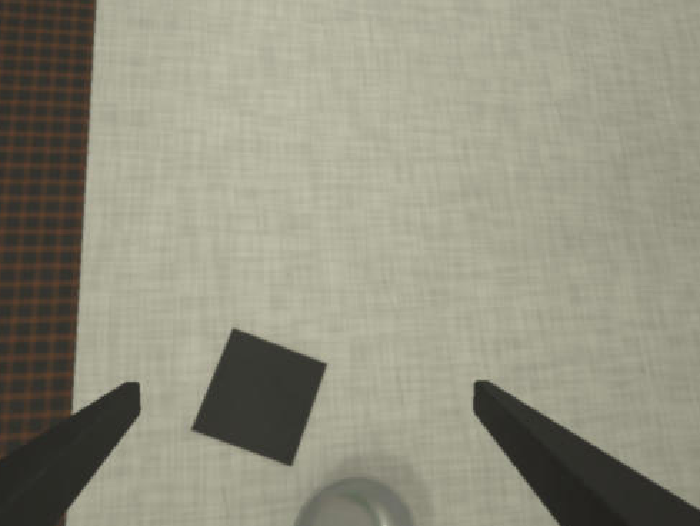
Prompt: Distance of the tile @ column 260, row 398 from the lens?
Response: It's 375mm away.

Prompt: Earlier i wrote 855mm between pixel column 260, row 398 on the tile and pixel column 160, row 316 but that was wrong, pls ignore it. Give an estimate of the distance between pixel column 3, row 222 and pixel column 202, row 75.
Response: About 1097mm.

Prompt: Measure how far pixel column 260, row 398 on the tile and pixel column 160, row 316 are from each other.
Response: 110mm or so.

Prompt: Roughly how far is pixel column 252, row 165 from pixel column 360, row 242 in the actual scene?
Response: roughly 126mm

